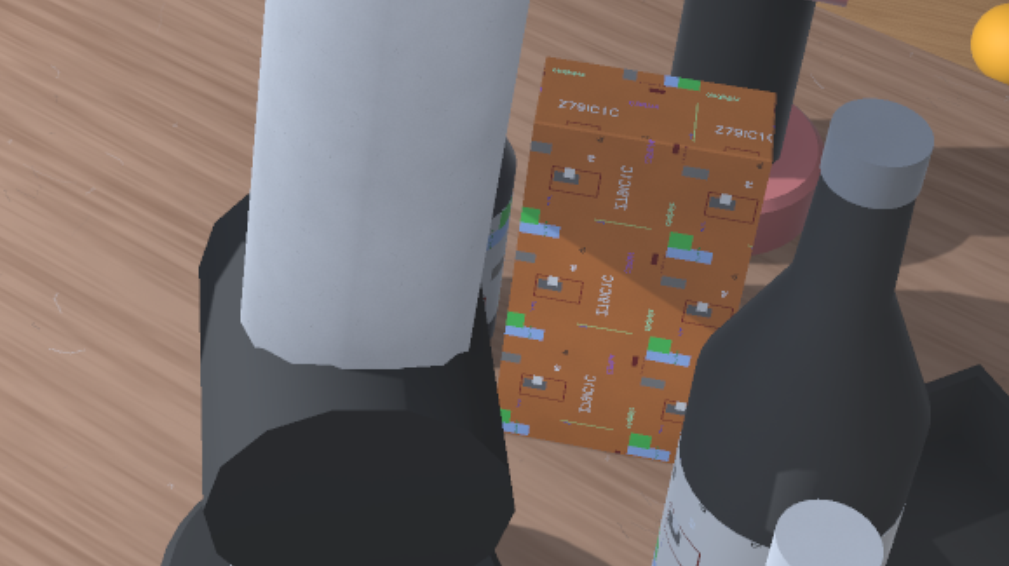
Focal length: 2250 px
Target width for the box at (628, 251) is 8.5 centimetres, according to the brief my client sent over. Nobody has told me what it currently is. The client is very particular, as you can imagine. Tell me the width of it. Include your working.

Distance ≈ 88.2 cm
Edge pixels: (518, 245), (743, 281)
Apparent size = √((743 − 518)² + (281 − 245)²) = 228 px
Real size = distance × apparent size ÷ focal length = 88.2 × 228 ÷ 2250 = 8.9 cm
